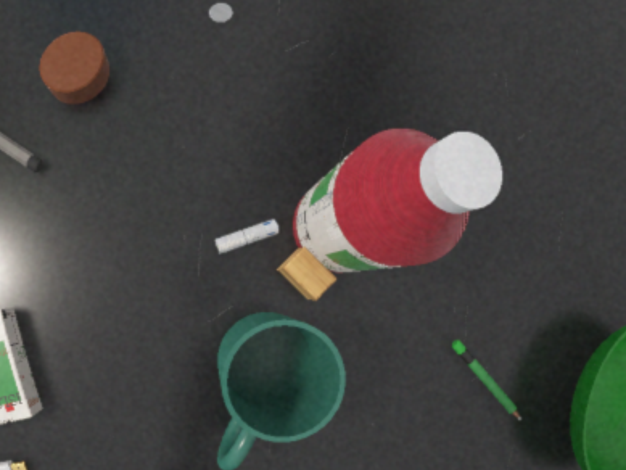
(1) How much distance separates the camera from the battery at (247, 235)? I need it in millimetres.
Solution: 334
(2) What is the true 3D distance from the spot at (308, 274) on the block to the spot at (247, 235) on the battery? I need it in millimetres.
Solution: 51
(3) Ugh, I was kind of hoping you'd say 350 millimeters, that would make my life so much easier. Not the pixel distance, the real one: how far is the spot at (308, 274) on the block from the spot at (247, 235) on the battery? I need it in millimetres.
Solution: 51
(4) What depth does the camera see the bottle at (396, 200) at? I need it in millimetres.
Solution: 203
